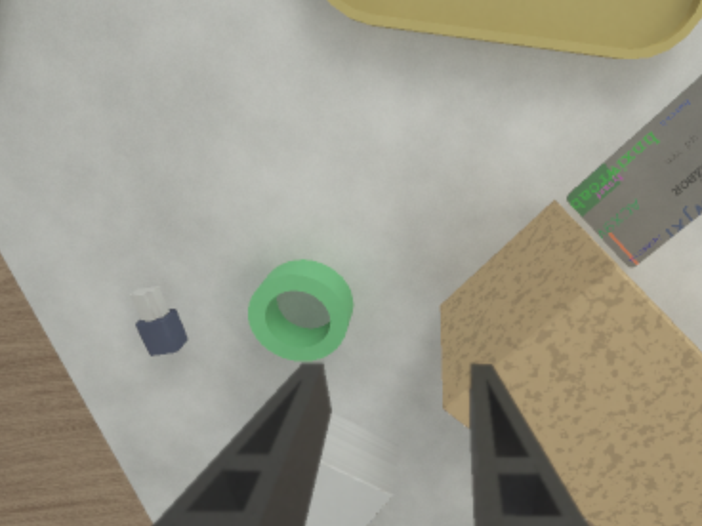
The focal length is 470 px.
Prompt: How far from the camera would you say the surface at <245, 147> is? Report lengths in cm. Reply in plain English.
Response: About 23 centimeters from the camera.

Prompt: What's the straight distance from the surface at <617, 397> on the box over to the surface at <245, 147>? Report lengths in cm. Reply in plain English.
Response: Approximately 19.1 centimeters.

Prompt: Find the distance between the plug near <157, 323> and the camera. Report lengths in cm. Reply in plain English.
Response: The camera is 25.8 centimeters from the plug near <157, 323>.

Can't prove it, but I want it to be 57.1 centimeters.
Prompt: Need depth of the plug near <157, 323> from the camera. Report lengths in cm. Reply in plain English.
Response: It's about 25.8 centimeters away.

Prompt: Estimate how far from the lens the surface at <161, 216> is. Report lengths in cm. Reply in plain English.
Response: About 25.1 centimeters from the camera.

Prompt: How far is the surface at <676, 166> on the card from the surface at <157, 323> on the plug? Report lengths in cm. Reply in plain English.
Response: Straight line: 26.5 centimeters.

